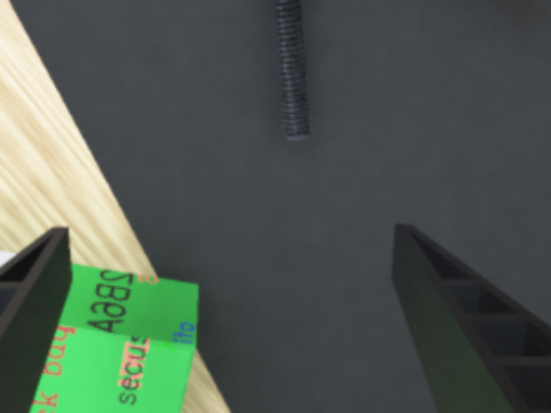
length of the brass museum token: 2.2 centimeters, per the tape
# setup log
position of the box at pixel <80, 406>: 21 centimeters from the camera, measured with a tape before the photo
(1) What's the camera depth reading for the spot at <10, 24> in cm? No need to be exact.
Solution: That's 20 centimeters.
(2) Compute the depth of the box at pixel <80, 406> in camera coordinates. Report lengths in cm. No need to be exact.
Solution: That's 21 centimeters.
